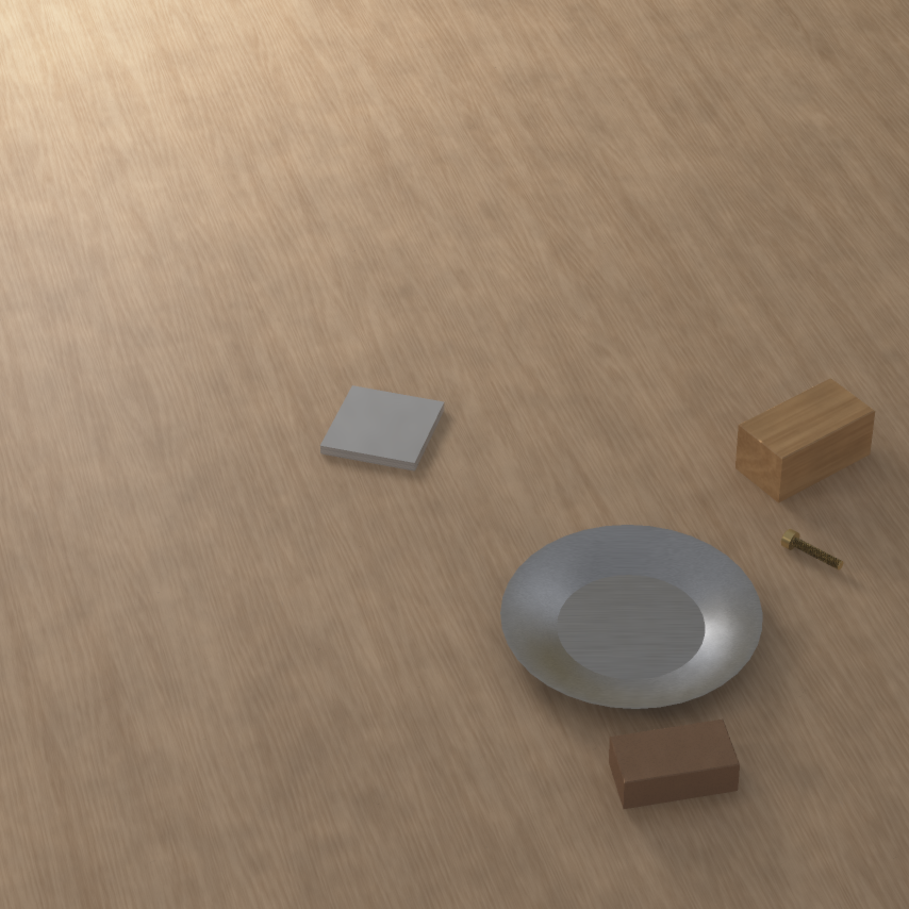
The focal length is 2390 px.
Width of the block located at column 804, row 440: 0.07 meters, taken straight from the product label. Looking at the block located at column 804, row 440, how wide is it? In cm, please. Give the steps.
Real size ≈ 7.0 cm, as given
Answer: 7.0 cm
